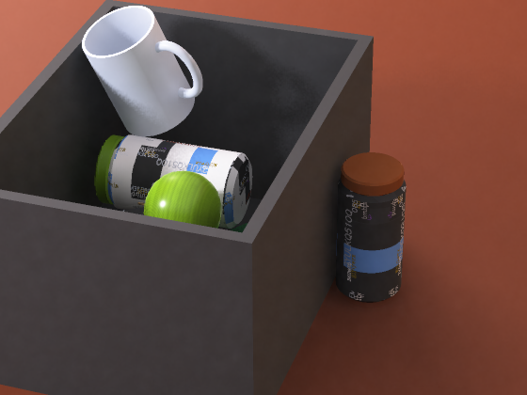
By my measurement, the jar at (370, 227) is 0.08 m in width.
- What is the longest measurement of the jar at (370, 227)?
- roughly 0.19 m
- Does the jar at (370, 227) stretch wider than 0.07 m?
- yes
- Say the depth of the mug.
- roughly 2.09 m
